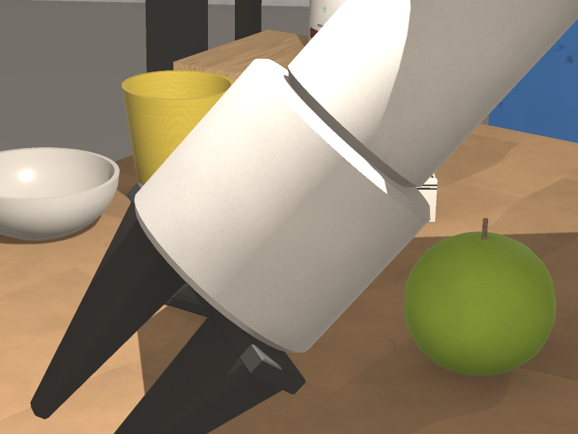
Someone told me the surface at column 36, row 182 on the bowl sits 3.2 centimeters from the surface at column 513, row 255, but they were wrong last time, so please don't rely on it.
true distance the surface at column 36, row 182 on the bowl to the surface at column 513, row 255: 35.5 centimeters
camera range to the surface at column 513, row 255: 68.5 centimeters
